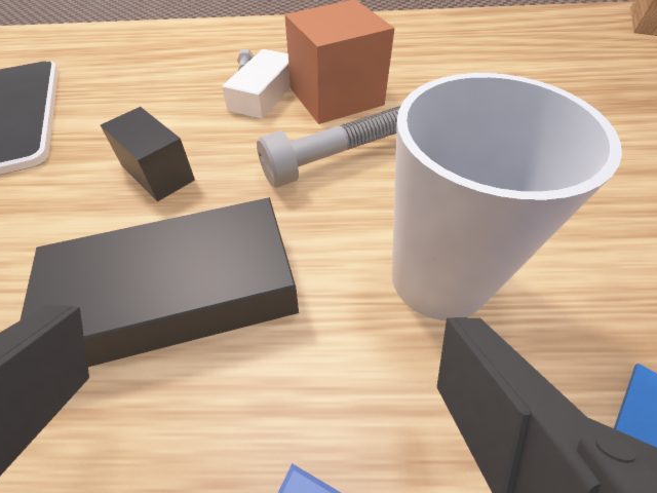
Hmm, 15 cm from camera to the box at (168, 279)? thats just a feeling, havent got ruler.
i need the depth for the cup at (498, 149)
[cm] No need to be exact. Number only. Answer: 16
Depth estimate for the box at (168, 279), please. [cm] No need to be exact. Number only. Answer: 16
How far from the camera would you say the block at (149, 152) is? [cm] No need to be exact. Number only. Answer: 20
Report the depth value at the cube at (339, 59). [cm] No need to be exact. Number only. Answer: 24
